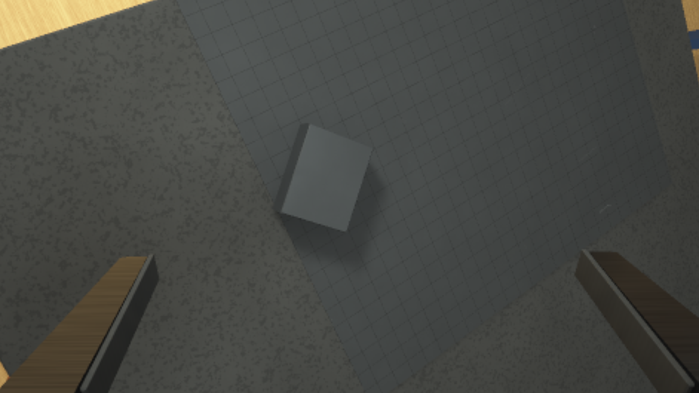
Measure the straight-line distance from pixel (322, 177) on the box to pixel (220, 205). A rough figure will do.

3 inches

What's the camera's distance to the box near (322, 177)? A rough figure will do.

15 inches

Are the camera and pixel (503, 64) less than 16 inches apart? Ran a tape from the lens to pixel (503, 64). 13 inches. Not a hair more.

yes

